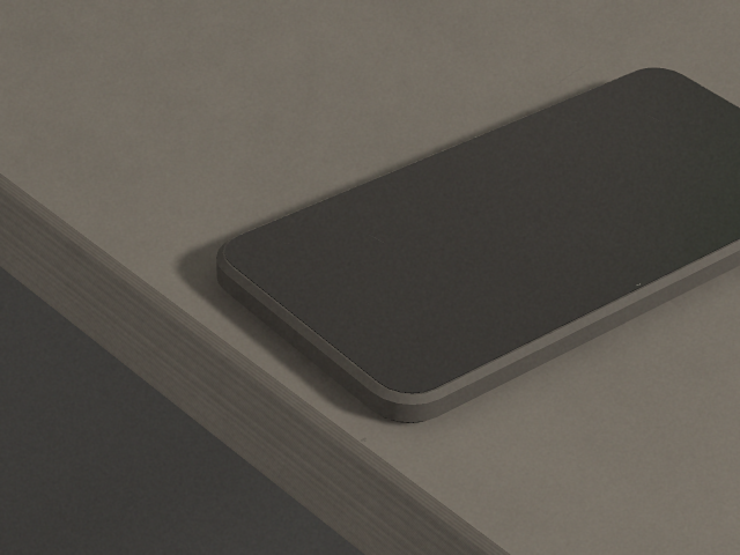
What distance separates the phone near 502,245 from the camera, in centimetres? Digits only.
51
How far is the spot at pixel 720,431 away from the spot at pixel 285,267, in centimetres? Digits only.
10.8
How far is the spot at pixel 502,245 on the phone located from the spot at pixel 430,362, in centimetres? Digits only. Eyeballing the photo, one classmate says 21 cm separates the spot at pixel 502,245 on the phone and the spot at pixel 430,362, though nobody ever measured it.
5
